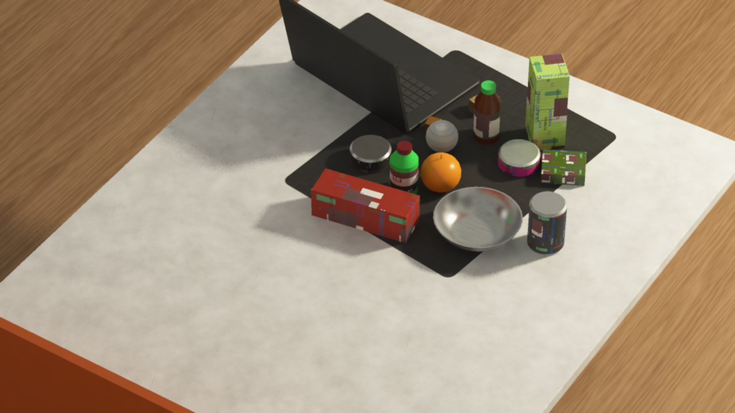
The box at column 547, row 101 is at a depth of 5.26 metres.
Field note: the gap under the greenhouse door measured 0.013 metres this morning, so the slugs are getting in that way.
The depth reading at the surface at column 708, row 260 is 6.06 metres.
